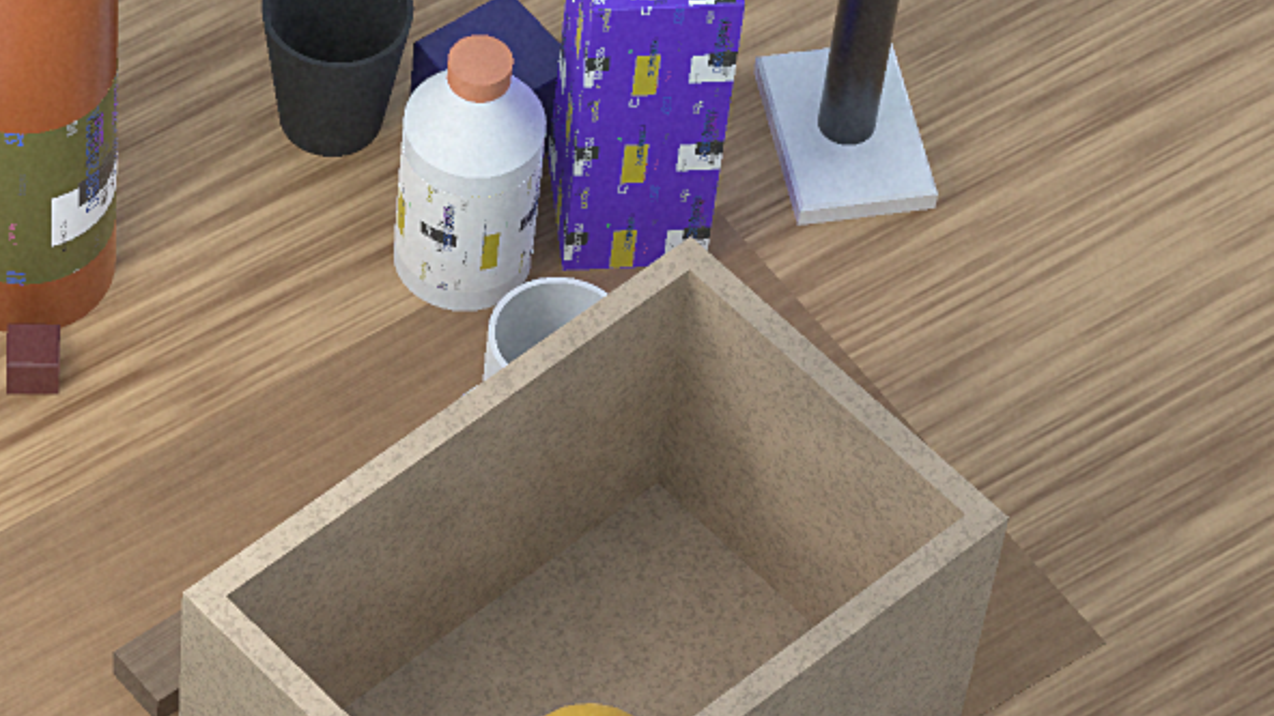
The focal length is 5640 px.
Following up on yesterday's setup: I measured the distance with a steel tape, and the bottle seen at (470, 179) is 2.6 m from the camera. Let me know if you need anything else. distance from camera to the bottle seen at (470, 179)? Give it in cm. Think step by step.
Distance = 260.0 cm, as given
So the depth is 260.0 cm.
